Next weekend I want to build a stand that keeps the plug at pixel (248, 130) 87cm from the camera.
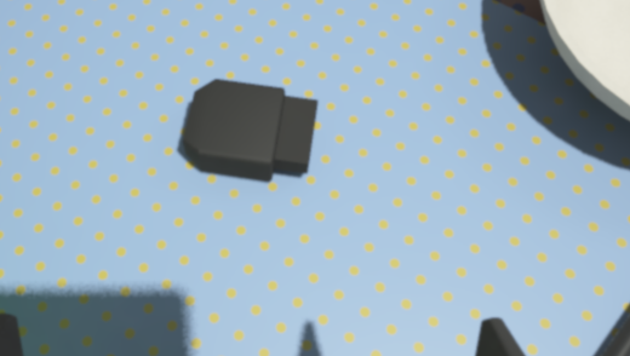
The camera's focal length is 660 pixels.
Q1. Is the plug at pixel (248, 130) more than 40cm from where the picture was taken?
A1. Nope.

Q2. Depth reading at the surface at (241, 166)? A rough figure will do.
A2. 20cm.

